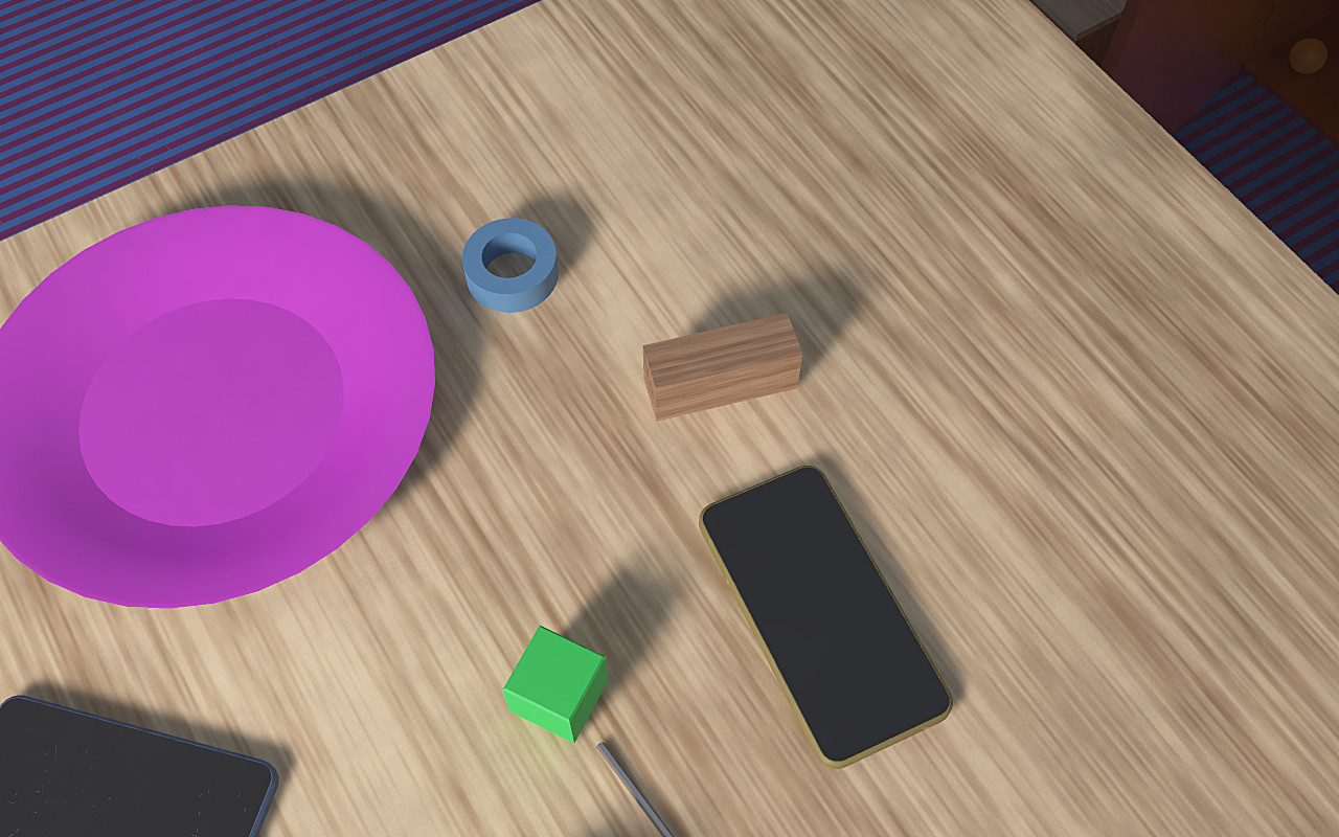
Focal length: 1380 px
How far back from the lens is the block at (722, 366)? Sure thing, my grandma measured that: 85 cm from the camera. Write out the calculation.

Distance from the camera ≈ 85.0 cm, as given
No estimate is needed, so the answer is 85.0 cm.
